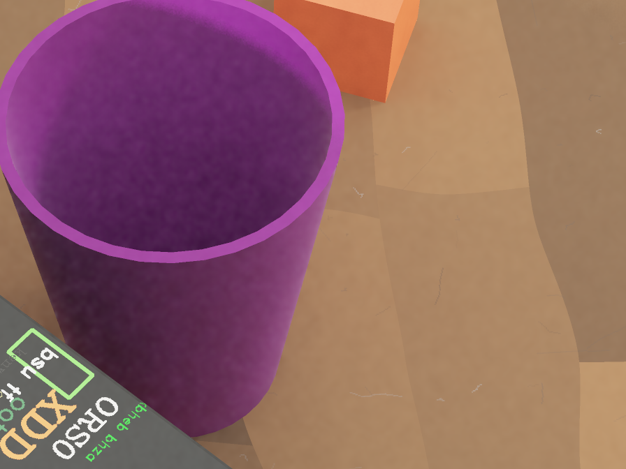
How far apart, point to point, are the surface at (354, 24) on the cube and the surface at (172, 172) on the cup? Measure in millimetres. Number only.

83

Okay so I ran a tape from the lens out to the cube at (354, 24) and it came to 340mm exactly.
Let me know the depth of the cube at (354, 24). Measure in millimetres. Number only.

340

